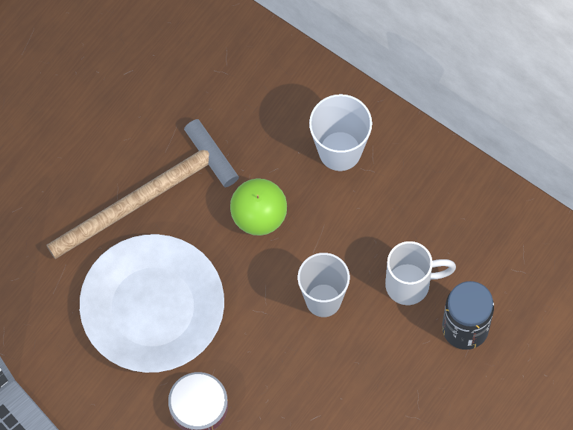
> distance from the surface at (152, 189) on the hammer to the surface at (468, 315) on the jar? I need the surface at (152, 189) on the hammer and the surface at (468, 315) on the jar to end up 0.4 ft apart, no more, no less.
~1.7 ft
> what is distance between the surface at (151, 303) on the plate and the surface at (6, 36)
~1.6 ft
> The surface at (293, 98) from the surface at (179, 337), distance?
~1.4 ft
